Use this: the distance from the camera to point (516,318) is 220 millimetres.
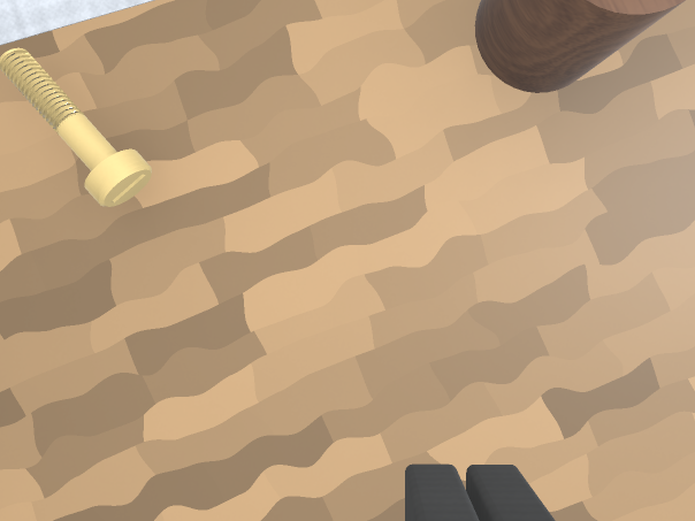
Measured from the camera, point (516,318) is 220 millimetres away.
